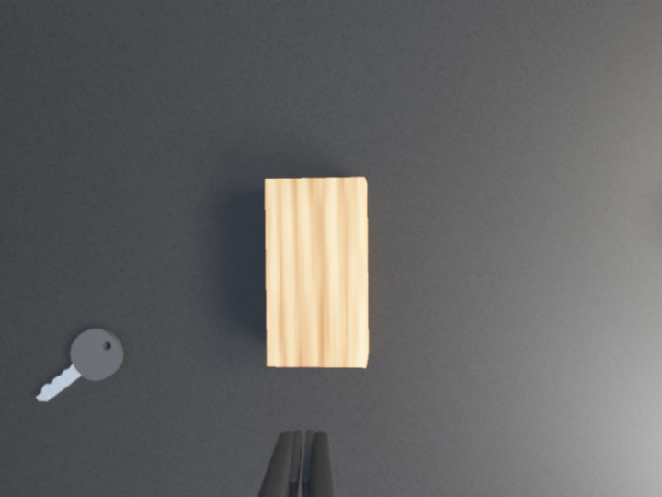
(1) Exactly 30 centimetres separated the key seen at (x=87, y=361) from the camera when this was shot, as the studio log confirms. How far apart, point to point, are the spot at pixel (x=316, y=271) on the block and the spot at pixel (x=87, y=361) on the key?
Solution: It comes to 13.1 centimetres.
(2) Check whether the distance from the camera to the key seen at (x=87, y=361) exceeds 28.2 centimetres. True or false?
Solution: True
